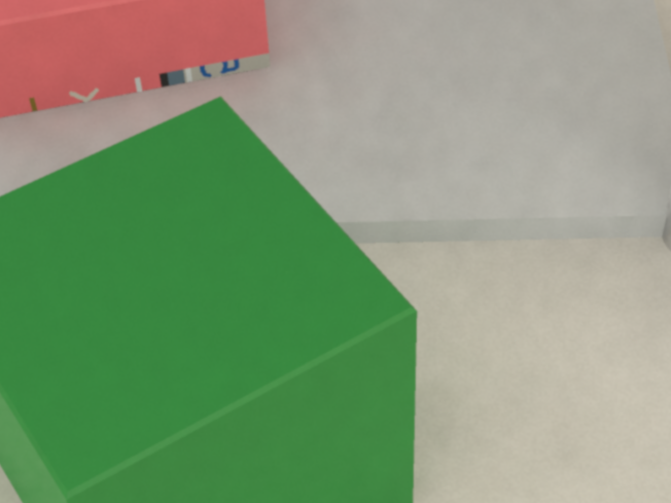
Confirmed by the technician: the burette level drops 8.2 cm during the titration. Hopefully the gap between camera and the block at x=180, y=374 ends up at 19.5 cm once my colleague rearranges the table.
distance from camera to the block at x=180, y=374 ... 21.5 cm
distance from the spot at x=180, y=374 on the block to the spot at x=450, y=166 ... 12.5 cm
